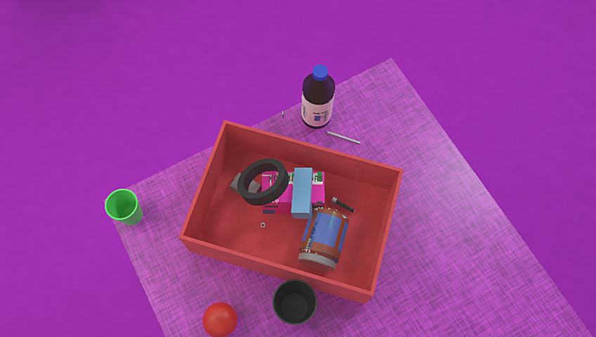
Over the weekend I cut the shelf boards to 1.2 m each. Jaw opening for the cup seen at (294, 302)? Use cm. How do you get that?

Depth ≈ 104.4 cm
Edges: (272, 302), (316, 302)
Apparent size = 316 − 272 = 44 px
Focal length ≈ 540 px
Actual size = depth × apparent size ÷ focal length = 104.4 × 44 ÷ 540 = 8.5 cm
